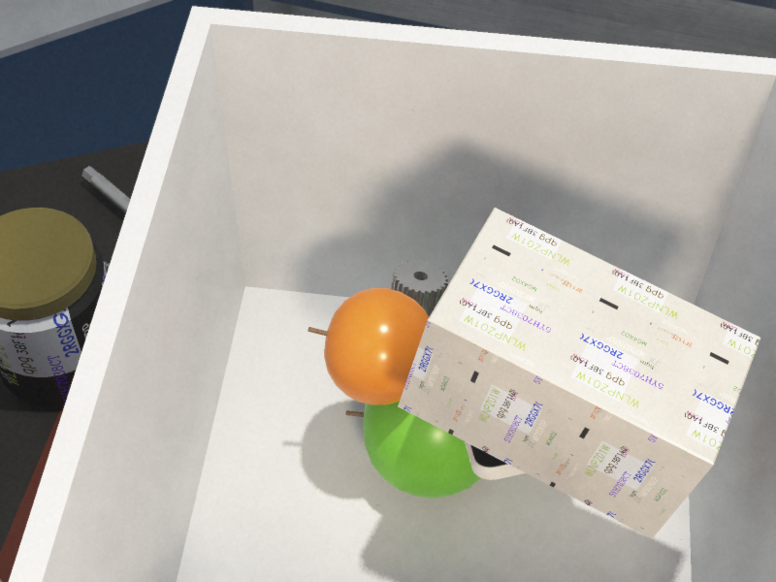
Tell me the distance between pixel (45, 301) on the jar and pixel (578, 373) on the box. 301mm.
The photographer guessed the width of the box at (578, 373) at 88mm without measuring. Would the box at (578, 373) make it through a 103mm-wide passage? No.
